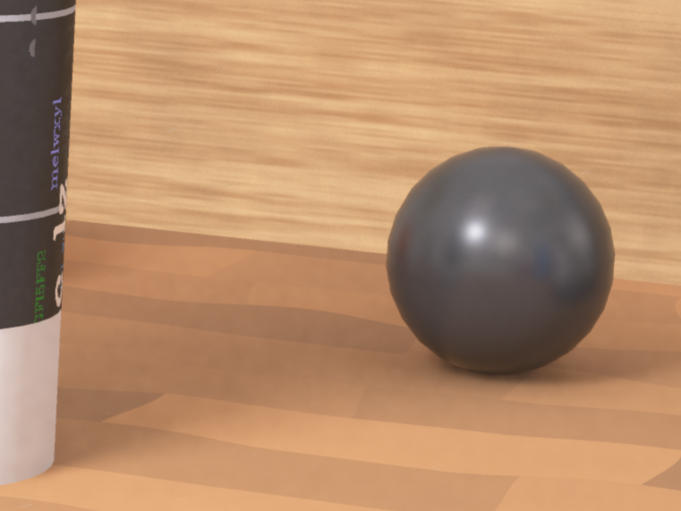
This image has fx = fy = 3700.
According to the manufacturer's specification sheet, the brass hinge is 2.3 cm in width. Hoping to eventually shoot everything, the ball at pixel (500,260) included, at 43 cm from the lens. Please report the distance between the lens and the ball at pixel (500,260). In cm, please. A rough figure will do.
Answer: I'd estimate 105 cm.
